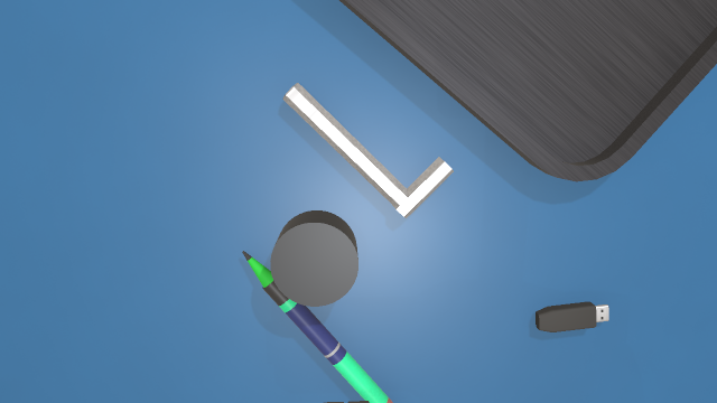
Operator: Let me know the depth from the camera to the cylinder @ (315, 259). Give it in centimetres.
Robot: About 20.9 cm.
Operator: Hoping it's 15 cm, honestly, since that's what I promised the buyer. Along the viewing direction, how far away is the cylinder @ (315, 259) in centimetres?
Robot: Close to 20.9 cm.
